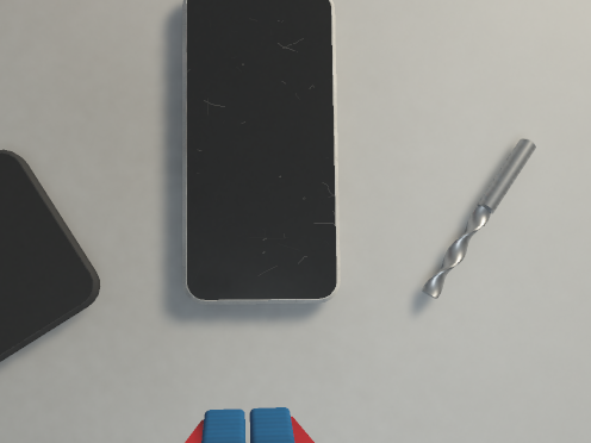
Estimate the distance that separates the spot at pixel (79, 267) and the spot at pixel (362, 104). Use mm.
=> About 146 millimeters
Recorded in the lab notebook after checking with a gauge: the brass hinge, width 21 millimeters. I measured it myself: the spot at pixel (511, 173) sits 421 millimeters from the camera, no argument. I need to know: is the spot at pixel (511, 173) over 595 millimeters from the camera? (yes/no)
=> No
